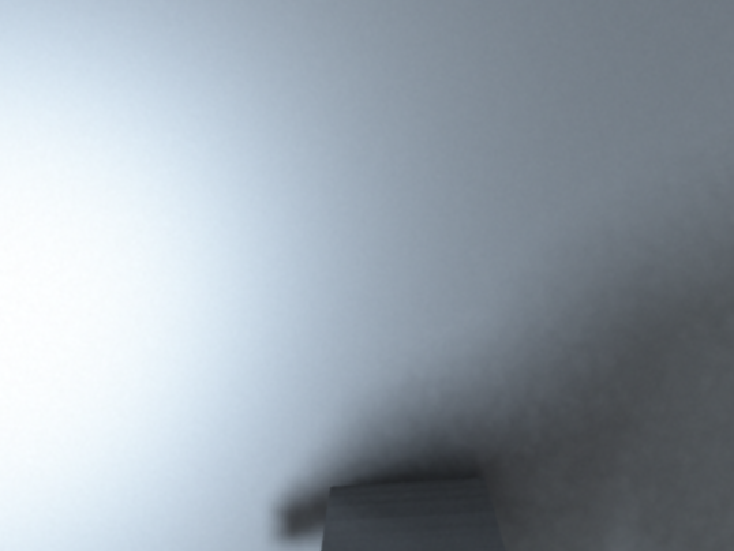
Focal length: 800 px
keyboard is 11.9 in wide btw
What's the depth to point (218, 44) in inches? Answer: Estimated at 6.4 in.
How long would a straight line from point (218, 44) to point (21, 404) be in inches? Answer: 3.5 in
